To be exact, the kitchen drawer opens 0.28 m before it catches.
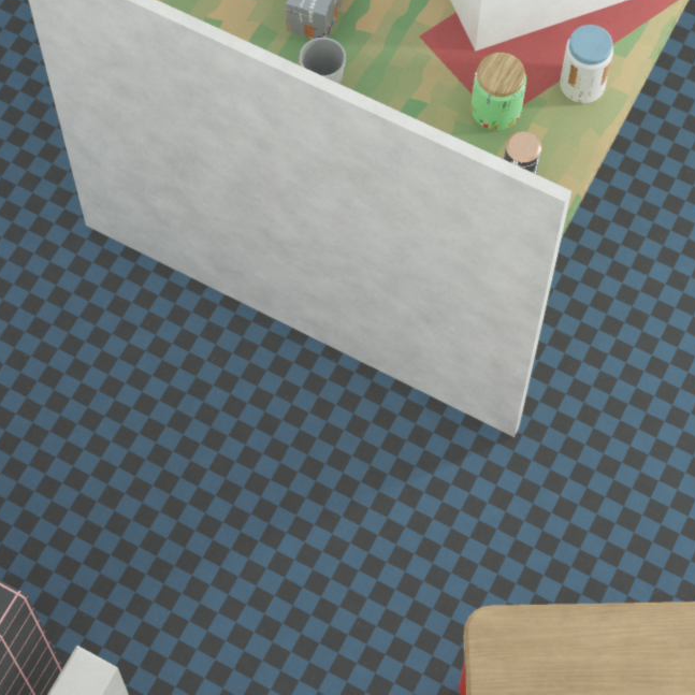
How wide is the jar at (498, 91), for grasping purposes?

Approx. 0.08 m

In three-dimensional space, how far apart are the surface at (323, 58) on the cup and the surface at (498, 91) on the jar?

Approx. 0.3 m

